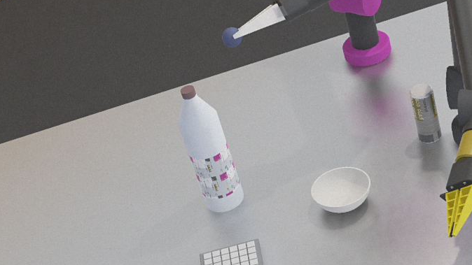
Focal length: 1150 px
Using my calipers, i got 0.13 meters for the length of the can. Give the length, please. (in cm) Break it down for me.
Physical span = 13.0 cm (from the question)
No estimate is needed, so the answer is 13.0 cm.
